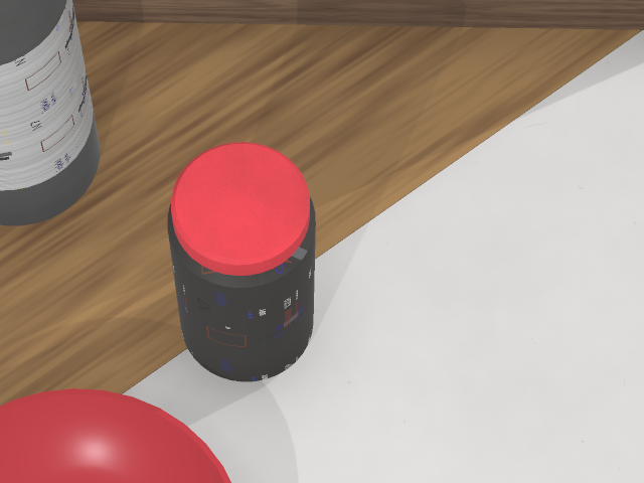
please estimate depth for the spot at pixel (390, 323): Roughly 946 mm.
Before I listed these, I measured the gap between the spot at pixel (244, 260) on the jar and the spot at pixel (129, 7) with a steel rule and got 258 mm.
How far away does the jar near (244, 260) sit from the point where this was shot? Roughly 805 mm.
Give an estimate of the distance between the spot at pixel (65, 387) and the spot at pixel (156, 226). Roughly 101 mm.
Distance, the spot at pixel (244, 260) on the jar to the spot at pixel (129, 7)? 258 mm.
